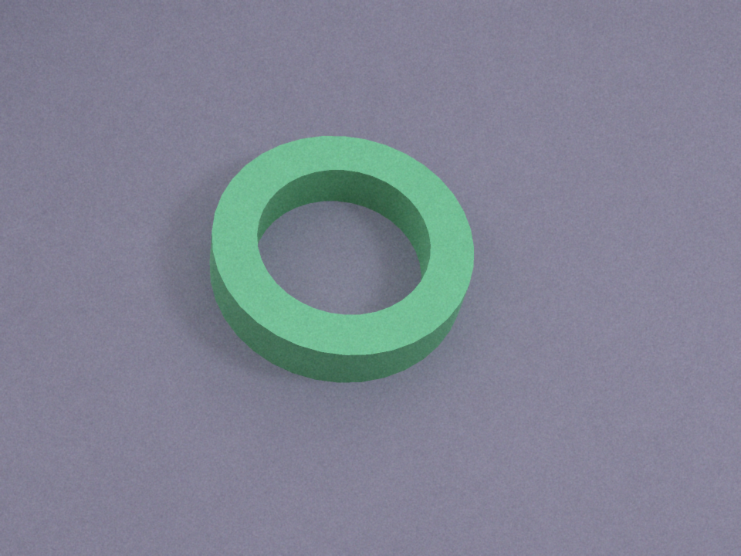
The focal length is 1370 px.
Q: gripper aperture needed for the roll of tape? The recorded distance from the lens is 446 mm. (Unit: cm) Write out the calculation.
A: Distance from the camera ≈ 44.6 cm (given)
Edge pixels: (213, 223), (465, 295)
Apparent span = √((465 − 213)² + (295 − 223)²) = 262 px
Physical span = distance from the camera × apparent span / focal length = 44.6 × 262 / 1370 = 8.5 cm
